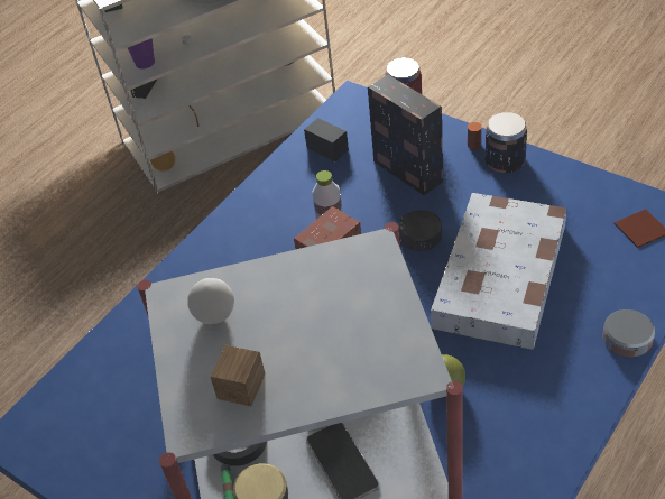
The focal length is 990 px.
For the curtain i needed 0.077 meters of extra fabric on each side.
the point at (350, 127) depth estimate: 2.2 meters
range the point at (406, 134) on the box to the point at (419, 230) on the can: 0.2 meters
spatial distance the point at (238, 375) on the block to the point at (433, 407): 0.5 meters
